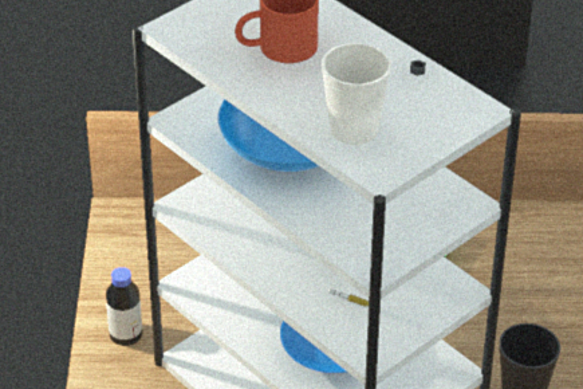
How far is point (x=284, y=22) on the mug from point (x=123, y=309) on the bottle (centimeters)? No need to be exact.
69 cm
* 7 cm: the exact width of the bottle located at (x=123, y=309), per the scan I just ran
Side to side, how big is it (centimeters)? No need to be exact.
7 cm
